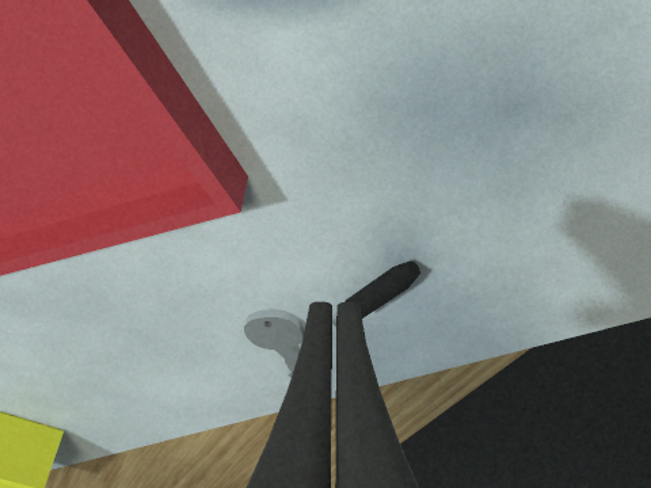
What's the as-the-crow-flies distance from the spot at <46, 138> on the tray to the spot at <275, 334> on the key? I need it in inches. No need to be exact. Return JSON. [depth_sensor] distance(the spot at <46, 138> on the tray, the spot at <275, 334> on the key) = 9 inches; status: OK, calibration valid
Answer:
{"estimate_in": 9}
